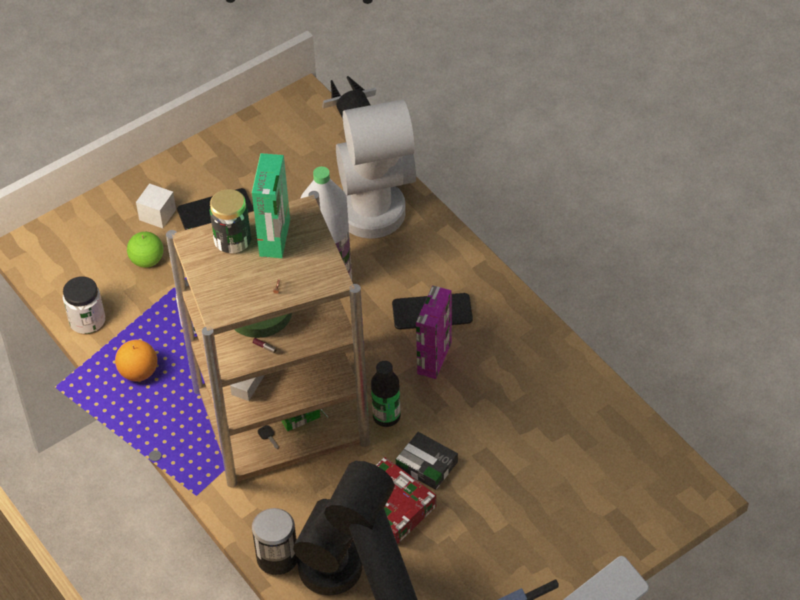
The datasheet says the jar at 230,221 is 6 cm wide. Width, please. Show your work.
Actual size = 6.0 cm (as stated)
There's nothing to calculate: the width is 6.0 cm.
